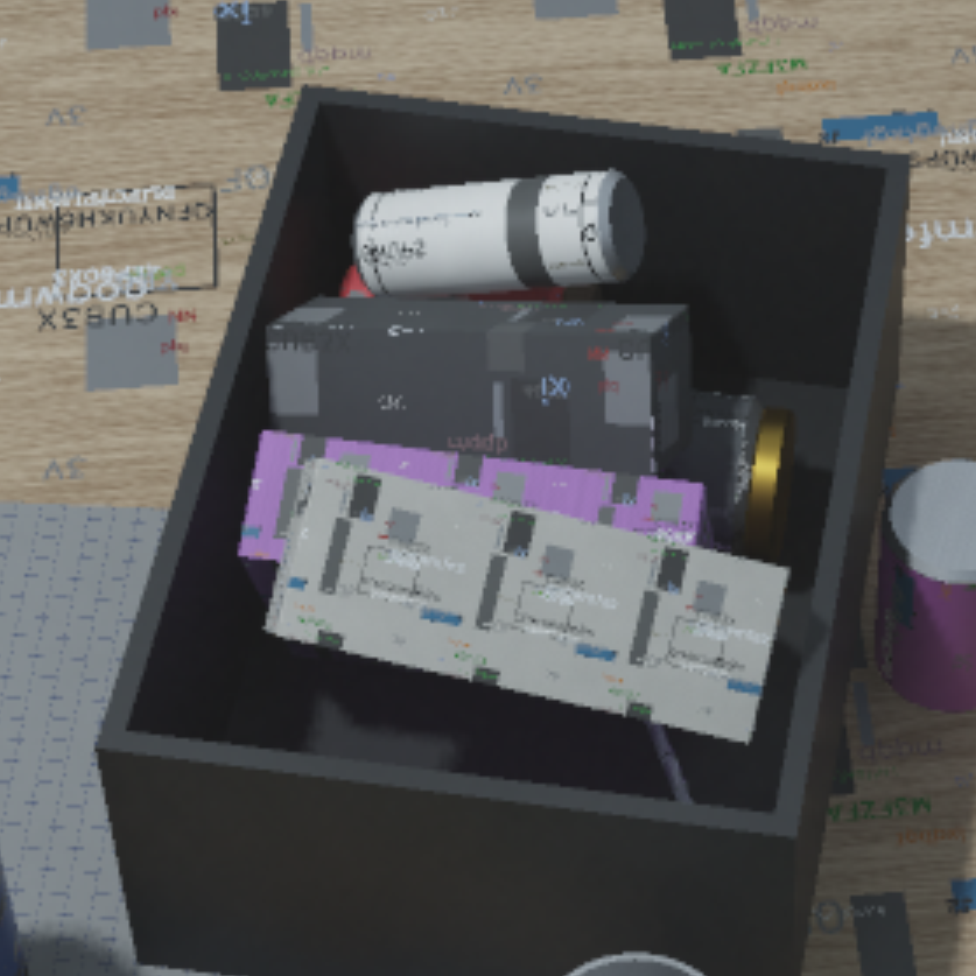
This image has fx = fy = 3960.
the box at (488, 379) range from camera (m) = 1.83
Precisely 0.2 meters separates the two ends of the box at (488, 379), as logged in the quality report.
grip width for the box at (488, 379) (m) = 0.07
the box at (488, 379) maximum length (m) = 0.2
